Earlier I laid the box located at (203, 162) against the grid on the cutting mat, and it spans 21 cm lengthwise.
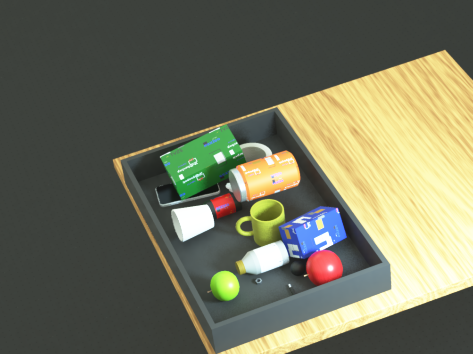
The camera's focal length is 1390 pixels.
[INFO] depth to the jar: 372 cm.
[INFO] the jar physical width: 10 cm.
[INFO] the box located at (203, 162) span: 21 cm.
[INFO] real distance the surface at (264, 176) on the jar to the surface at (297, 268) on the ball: 28 cm.
